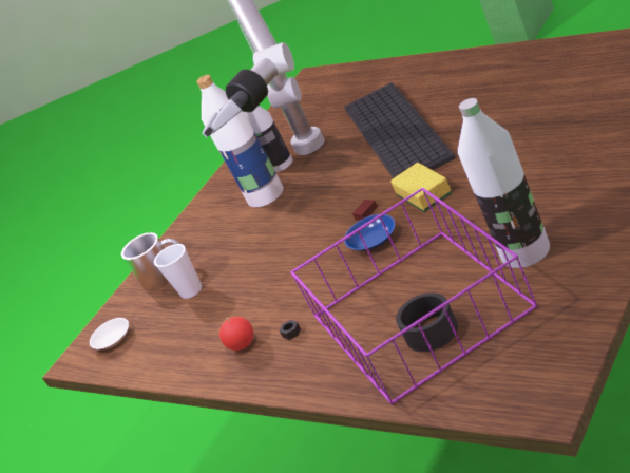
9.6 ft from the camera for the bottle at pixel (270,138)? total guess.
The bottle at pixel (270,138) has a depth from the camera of 7.9 ft.
